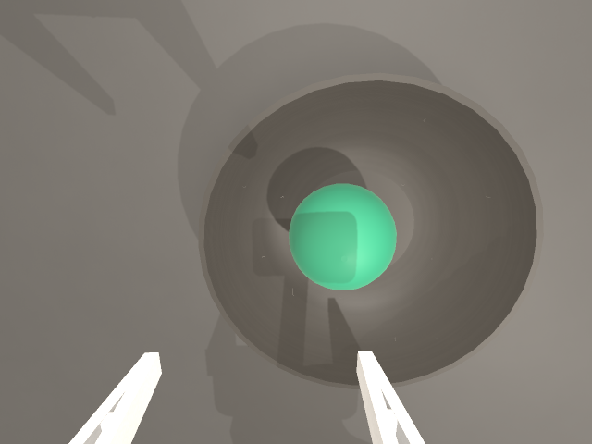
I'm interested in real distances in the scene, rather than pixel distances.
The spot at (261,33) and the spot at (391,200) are 118 mm apart.
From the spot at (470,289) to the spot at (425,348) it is 43 mm.
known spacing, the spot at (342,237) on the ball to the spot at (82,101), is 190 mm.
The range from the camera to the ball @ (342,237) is 183 mm.
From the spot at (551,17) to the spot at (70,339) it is 400 mm.
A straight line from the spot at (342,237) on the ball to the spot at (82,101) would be 190 mm long.
